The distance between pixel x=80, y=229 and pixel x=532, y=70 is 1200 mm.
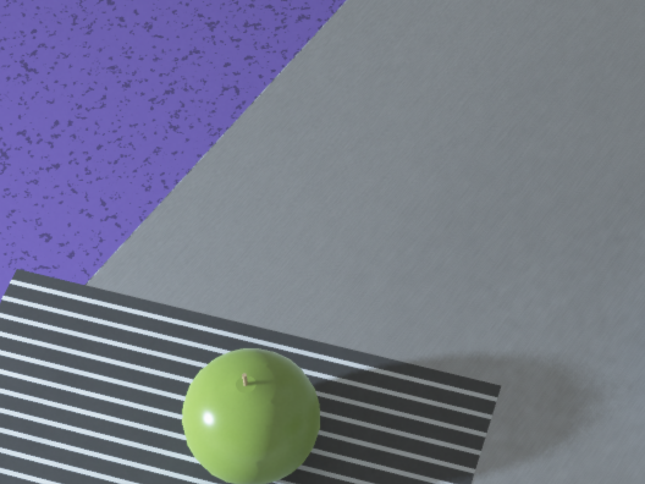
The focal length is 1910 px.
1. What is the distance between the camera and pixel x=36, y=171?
The camera is 2734 mm from pixel x=36, y=171.
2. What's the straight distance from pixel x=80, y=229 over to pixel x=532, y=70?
It comes to 1200 mm.
